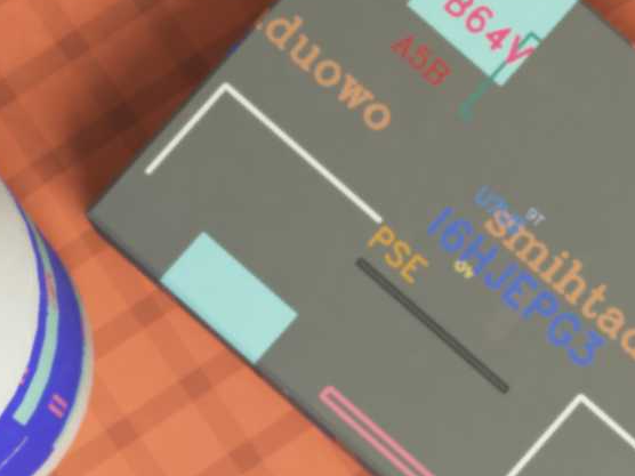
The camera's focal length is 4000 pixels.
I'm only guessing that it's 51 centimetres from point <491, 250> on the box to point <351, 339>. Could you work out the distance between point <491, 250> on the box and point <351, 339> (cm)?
2.4 centimetres
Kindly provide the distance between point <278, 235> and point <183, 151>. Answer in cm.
1.8 centimetres
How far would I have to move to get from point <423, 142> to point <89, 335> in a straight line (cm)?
6 centimetres
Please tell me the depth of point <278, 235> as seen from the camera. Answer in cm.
56.8 centimetres
